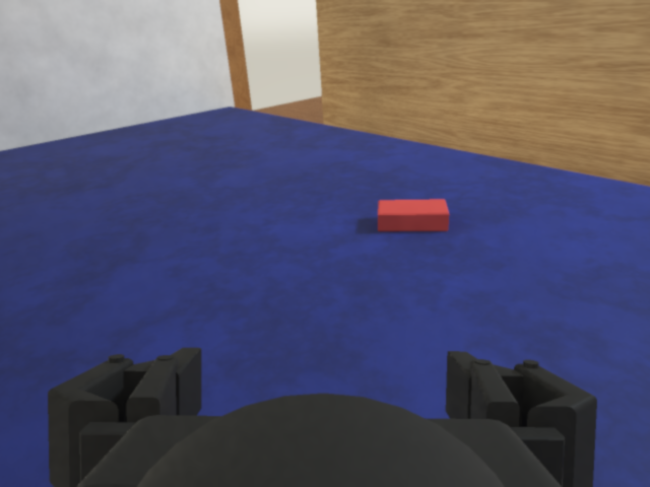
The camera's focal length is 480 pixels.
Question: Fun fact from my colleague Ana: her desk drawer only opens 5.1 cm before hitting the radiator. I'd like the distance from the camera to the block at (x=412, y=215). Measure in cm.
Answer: 41

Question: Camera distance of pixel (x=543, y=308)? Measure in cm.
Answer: 30.3

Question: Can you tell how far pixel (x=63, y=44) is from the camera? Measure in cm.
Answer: 81

